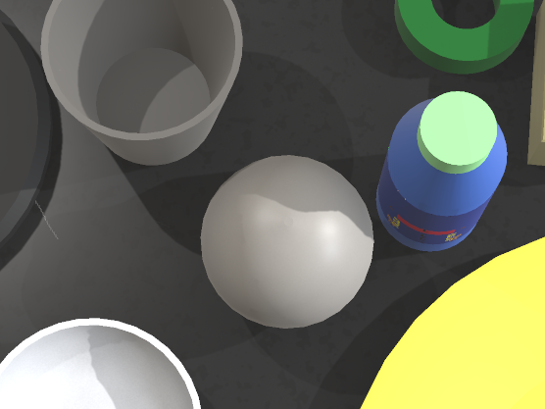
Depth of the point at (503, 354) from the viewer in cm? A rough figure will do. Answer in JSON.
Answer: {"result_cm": 74}
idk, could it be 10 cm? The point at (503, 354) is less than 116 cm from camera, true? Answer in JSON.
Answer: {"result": true}
